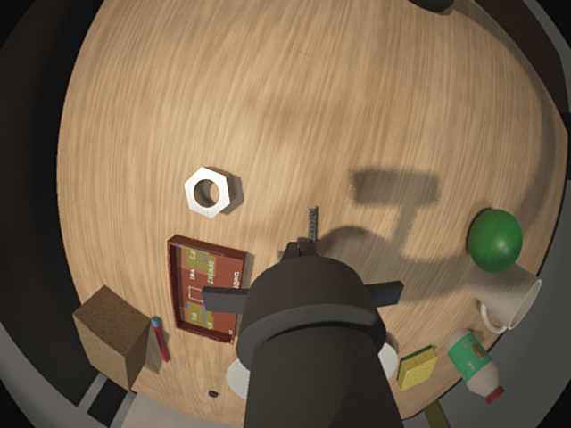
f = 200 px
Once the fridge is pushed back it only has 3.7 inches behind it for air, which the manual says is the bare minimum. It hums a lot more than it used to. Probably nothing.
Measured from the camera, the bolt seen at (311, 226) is 6 inches away.
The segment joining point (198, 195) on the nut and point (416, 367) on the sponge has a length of 13.6 inches.
